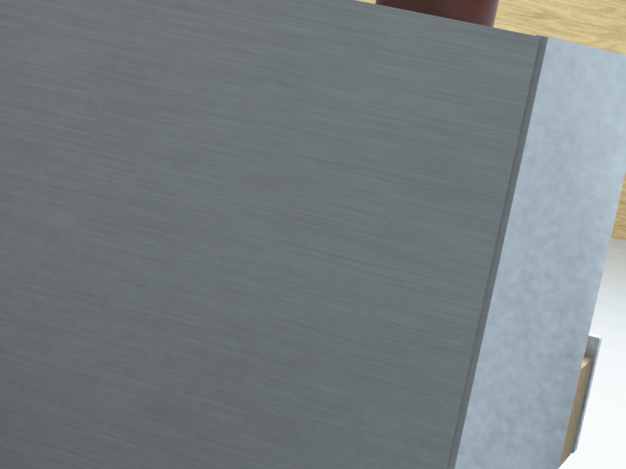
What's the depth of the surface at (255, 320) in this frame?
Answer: ~68.9 cm
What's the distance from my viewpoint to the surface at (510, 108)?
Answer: ~64.2 cm
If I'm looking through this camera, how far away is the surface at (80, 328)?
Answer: ~71.9 cm
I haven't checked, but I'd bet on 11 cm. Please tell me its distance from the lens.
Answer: ~71.9 cm
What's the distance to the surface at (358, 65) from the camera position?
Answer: ~66.4 cm
